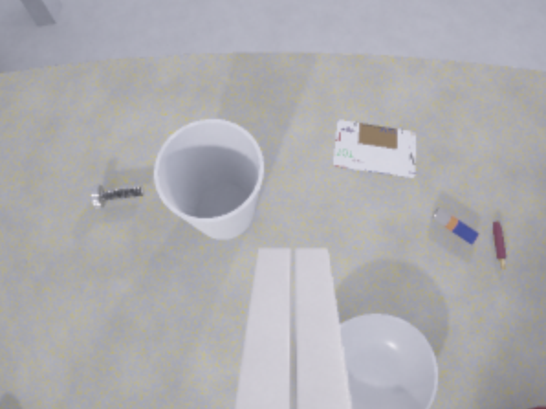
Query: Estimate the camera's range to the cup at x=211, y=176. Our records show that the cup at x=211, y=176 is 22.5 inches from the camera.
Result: 22.5 inches
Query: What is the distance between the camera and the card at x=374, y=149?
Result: ~24 inches
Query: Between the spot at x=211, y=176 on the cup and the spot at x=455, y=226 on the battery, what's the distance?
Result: ~12.5 inches
